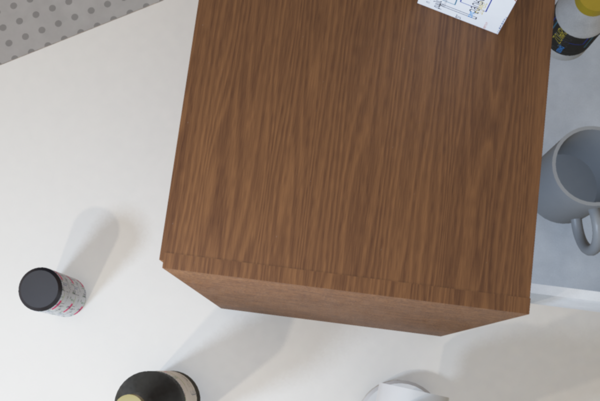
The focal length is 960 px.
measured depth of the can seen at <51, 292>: 45.1 inches
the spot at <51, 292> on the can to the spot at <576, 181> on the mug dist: 24.5 inches
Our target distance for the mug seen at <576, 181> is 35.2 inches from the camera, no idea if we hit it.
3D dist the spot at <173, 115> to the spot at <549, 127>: 23 inches
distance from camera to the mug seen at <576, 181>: 35.3 inches
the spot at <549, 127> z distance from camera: 35.8 inches
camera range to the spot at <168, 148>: 51.7 inches
